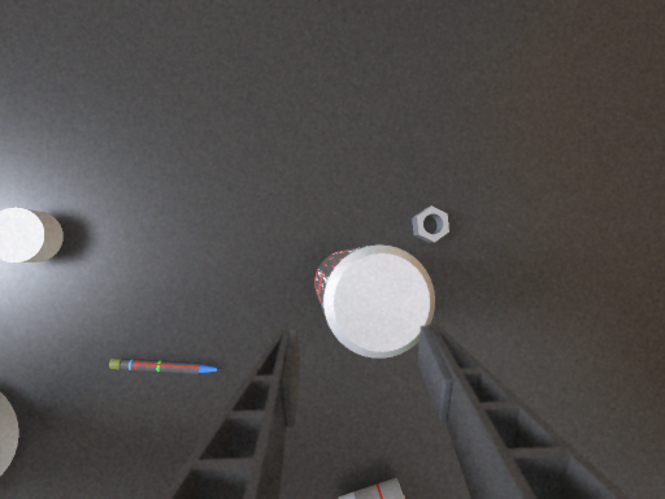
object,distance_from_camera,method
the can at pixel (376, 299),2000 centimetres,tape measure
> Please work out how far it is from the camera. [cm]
I think there's been a mix-up: it looks like 16.3 centimetres, not 2000 centimetres.
